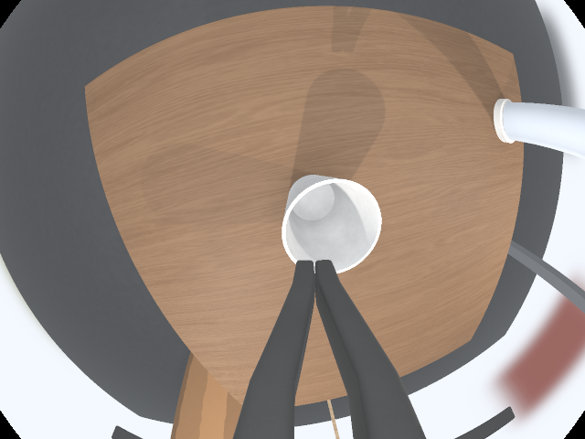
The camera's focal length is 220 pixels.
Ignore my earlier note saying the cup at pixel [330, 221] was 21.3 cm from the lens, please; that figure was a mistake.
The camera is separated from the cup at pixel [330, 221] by 26.7 cm.
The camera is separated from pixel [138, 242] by 27.4 cm.
